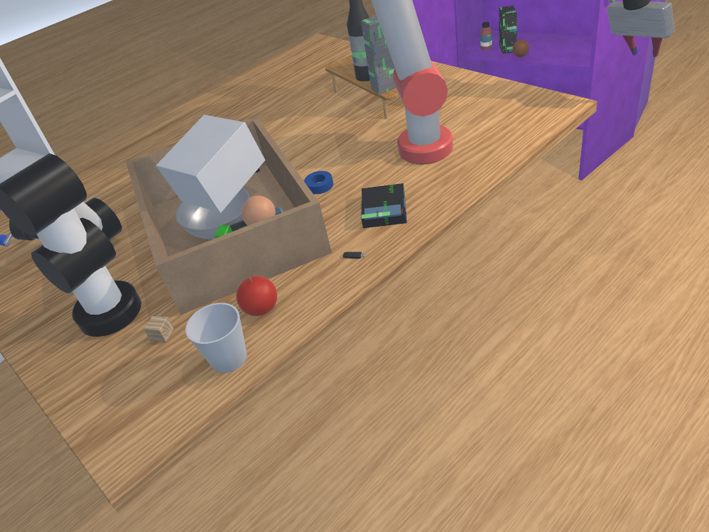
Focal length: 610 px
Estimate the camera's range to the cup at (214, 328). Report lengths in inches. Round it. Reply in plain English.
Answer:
In camera coordinates, the cup at (214, 328) has a depth of 39 inches.
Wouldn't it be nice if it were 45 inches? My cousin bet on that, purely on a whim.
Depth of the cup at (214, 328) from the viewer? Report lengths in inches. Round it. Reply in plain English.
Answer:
The camera is separated from the cup at (214, 328) by 39 inches.
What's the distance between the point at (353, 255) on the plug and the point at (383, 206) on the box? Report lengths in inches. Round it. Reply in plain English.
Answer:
From the point at (353, 255) on the plug to the point at (383, 206) on the box it is 5 inches.
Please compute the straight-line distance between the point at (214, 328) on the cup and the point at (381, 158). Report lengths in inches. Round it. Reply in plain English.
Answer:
The direct distance between the point at (214, 328) on the cup and the point at (381, 158) works out to 23 inches.
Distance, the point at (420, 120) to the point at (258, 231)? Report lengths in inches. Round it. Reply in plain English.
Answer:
The segment joining the point at (420, 120) and the point at (258, 231) has a length of 18 inches.
